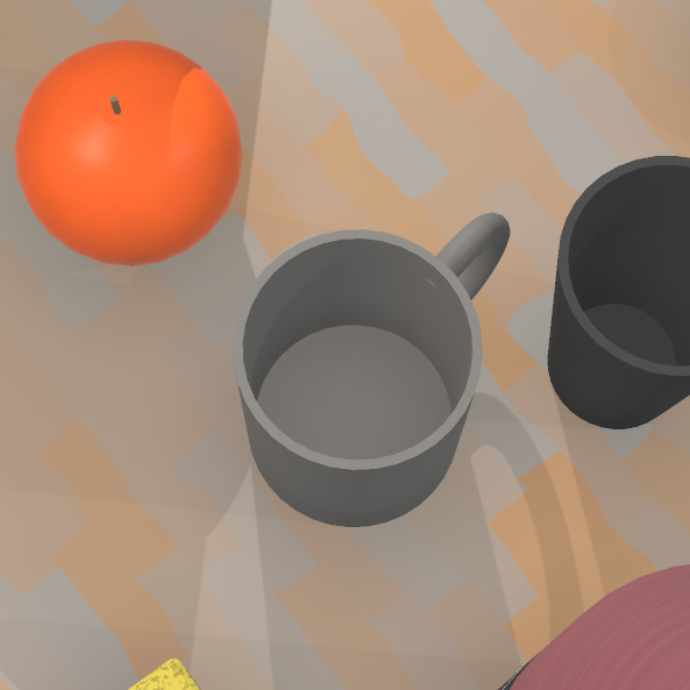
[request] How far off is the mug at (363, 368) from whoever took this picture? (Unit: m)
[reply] about 0.611 metres
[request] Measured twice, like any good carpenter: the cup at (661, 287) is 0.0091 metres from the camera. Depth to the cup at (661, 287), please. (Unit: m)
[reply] Roughly 0.595 metres. The 0.0091 metres figure must have the wrong number or unit.
